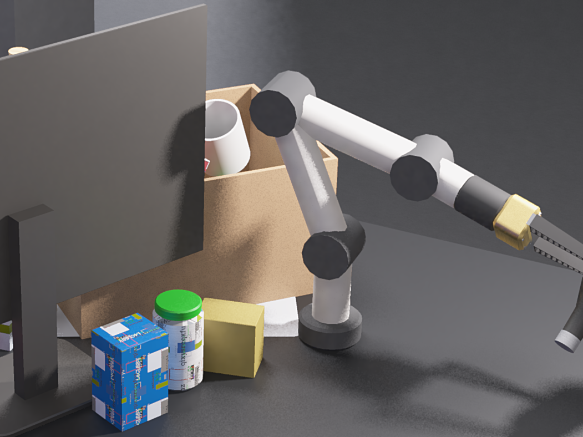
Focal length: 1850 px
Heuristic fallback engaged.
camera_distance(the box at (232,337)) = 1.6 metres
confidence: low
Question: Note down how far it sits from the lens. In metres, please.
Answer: 2.55

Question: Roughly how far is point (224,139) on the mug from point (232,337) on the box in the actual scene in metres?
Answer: 0.34

